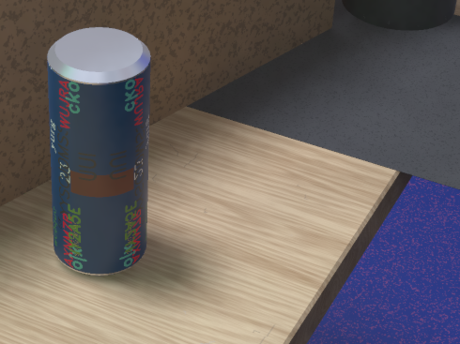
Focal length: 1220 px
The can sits 0.63 metres from the camera.
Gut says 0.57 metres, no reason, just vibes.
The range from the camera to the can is 0.63 metres.
